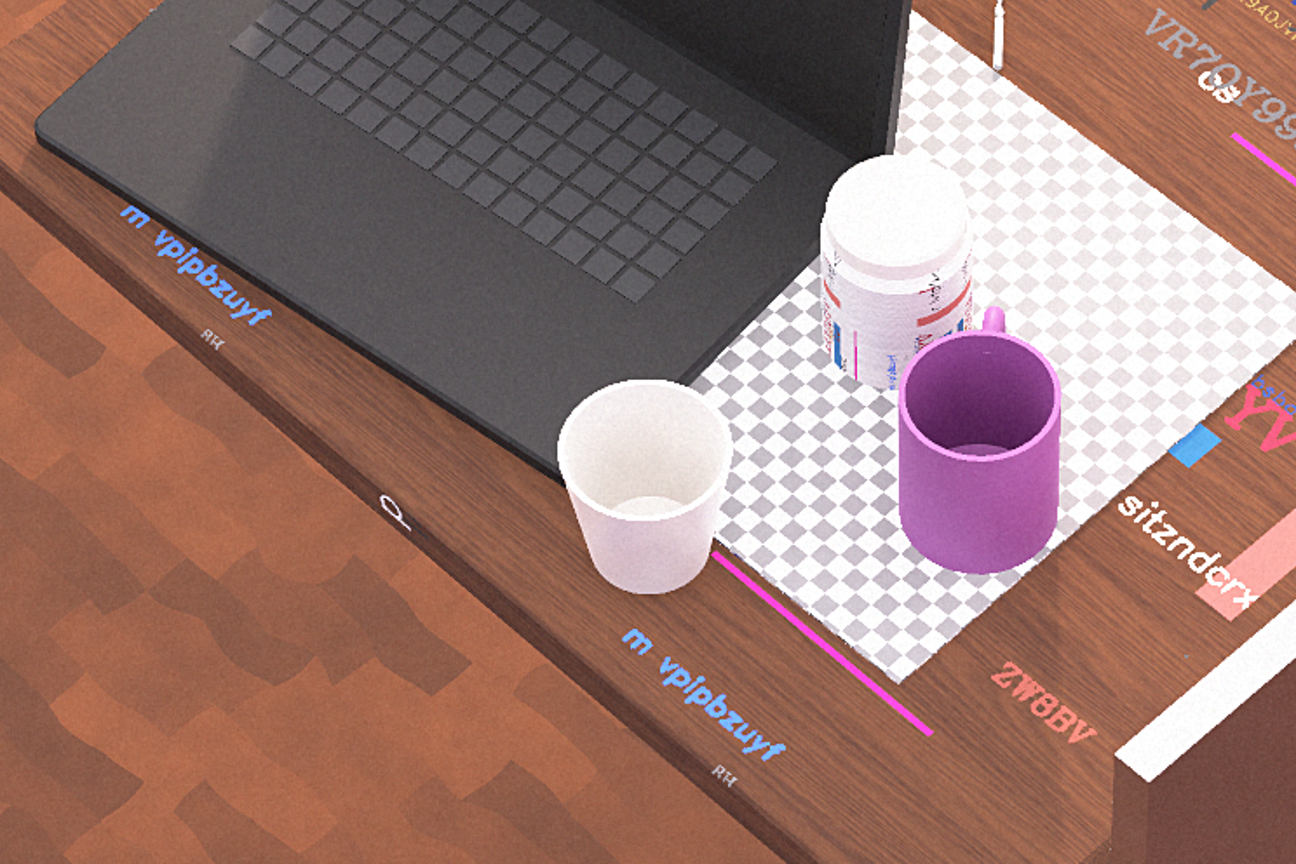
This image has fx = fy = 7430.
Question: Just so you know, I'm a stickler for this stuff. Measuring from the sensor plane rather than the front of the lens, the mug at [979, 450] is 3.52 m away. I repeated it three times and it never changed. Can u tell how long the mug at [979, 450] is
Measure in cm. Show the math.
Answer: Distance from the camera ≈ 352.0 cm, as given
Opposite edges: (979, 330), (979, 573)
Size in the image = 573 − 330 = 243 px
Real size = distance from the camera × size in the image ÷ focal length = 352.0 × 243 ÷ 7430 = 11.5 cm
